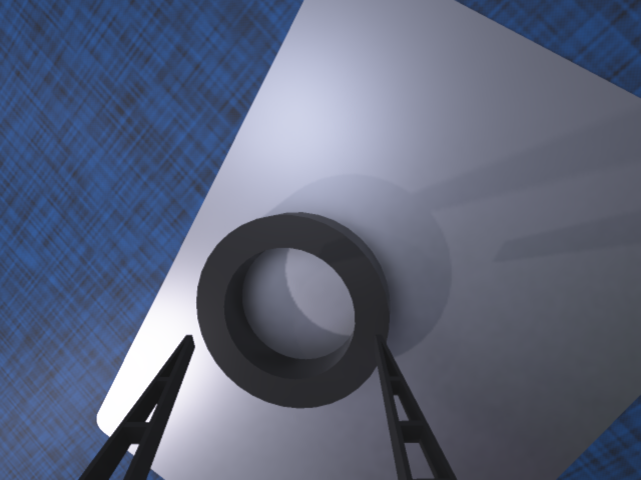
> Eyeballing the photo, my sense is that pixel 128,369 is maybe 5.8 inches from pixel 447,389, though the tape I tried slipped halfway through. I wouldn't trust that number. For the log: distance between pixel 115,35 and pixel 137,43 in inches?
~0.7 inches.
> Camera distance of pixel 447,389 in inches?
~7.9 inches.
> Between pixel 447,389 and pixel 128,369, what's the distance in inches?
~8.6 inches.
